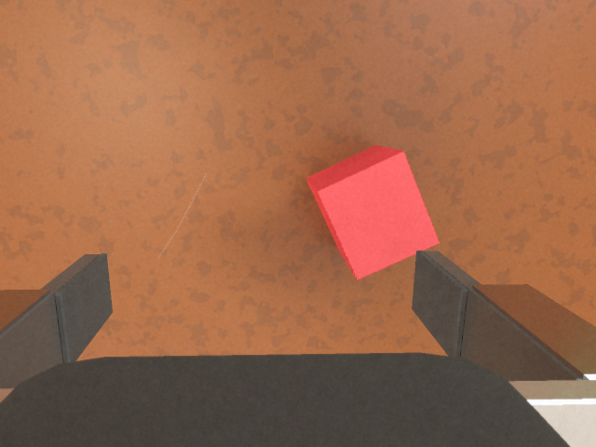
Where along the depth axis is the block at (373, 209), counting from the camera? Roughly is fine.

22 cm from the camera.

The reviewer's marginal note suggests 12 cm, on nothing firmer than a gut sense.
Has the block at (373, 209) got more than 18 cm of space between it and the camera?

yep

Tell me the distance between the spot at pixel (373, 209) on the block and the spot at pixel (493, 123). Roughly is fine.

approx 11 cm

